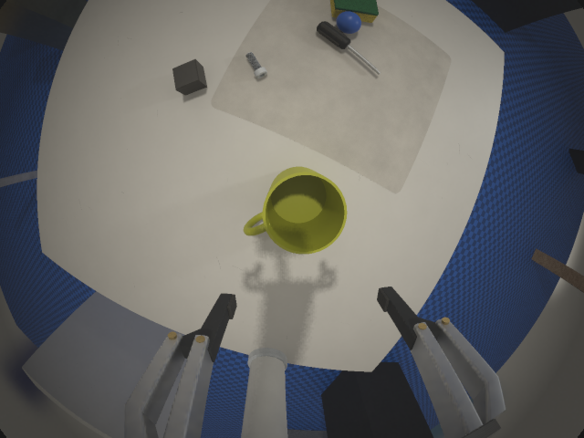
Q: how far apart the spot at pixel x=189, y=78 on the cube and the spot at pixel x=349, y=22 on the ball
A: ~248 mm.
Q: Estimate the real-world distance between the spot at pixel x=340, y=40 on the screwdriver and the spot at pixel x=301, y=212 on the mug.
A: ~278 mm.
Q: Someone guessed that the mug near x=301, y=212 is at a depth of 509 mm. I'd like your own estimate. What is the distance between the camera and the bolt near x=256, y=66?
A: ~271 mm.
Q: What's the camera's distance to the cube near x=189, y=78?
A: ~250 mm.
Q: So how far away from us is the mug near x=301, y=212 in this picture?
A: ~347 mm.
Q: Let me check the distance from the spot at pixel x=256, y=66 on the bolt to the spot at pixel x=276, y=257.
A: ~306 mm.
